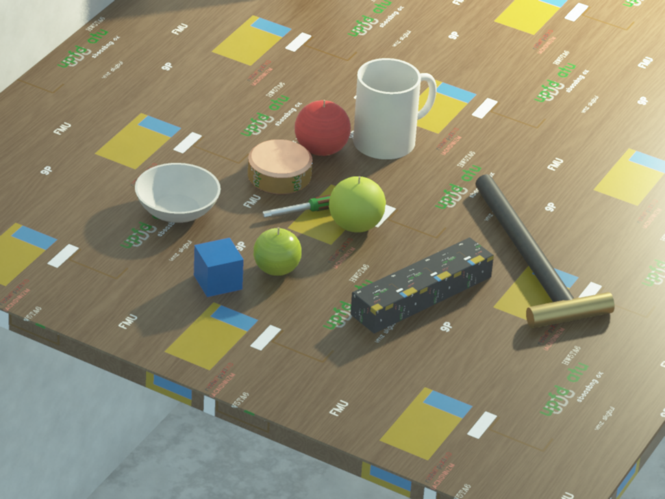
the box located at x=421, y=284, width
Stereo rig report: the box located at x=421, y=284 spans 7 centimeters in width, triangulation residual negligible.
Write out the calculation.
Physical span ≈ 7.0 cm (given)
Answer: 7.0 cm
